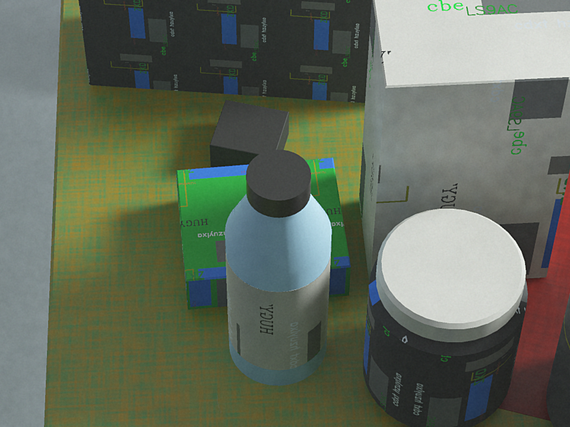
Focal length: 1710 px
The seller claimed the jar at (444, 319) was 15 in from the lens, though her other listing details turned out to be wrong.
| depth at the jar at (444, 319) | 31 in |
